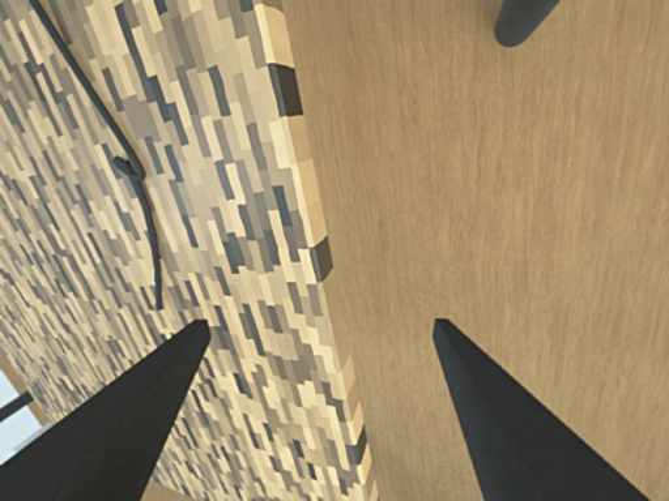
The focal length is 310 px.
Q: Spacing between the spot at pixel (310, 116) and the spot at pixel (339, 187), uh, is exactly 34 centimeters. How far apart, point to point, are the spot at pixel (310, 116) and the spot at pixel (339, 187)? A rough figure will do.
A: 34 centimeters, as you mentioned.
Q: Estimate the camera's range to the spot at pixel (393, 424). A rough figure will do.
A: 200 centimeters.
